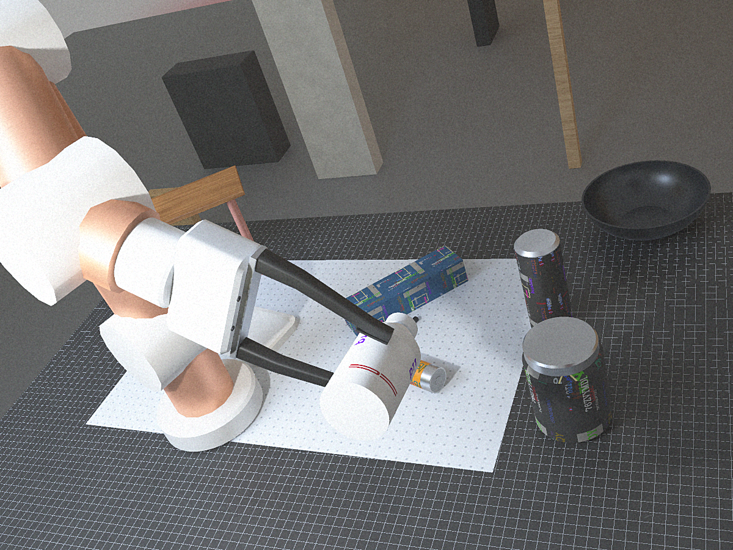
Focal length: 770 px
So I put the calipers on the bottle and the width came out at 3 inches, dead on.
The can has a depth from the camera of 48 inches.
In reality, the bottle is 3 inches wide.
